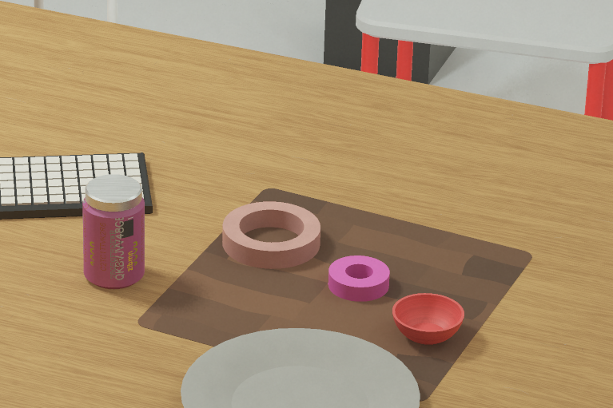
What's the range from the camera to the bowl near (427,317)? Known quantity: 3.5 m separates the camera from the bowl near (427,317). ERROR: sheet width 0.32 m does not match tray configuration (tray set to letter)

3.5 m.

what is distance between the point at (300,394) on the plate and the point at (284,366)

Approximately 0.07 m.

